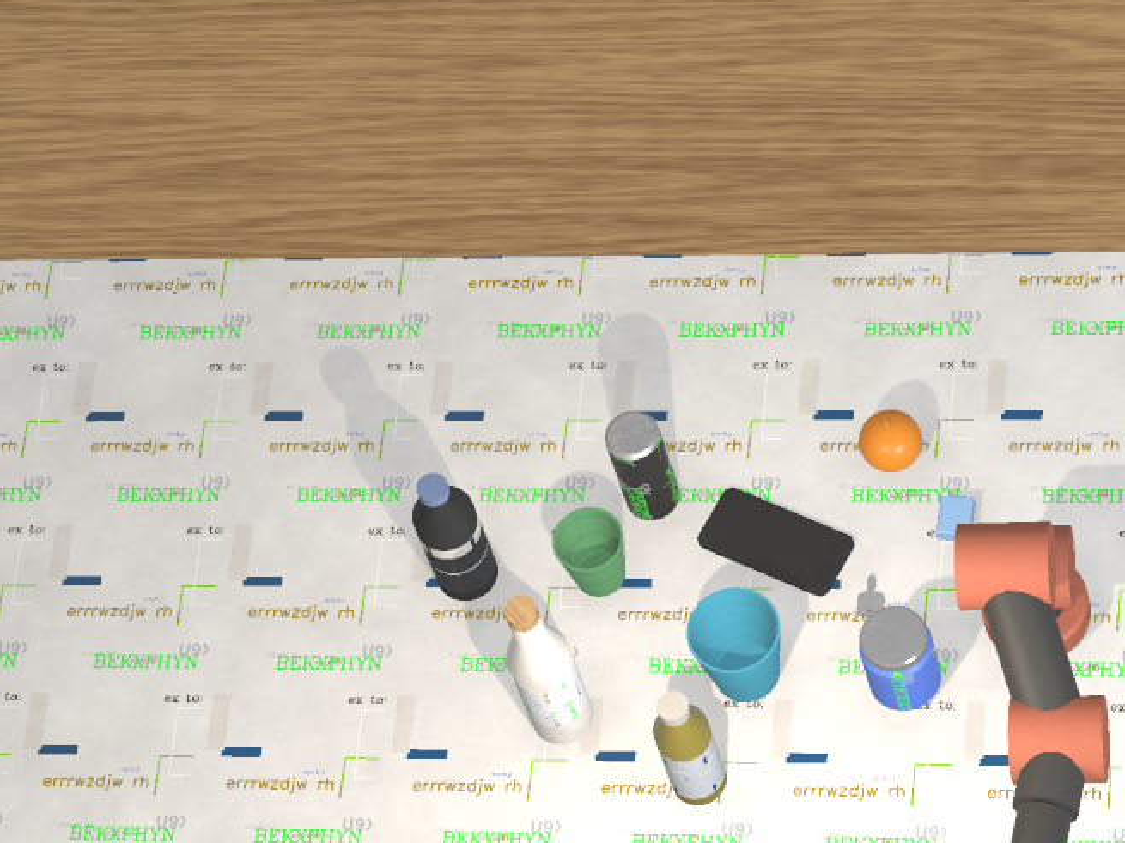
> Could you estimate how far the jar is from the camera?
Approximately 17 feet
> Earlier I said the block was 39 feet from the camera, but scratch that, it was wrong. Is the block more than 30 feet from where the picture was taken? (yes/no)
No
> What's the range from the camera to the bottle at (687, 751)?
Approximately 17 feet
